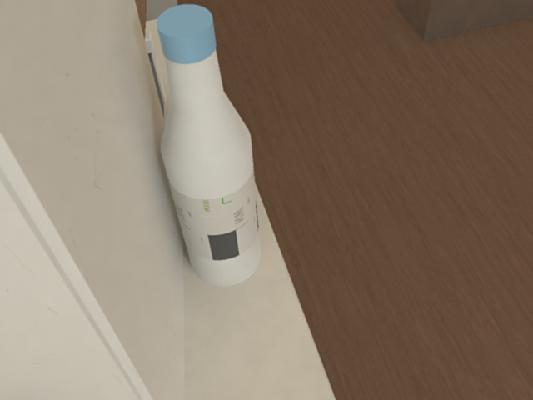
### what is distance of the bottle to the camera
34.8 cm

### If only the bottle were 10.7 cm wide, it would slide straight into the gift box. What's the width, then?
5.7 cm

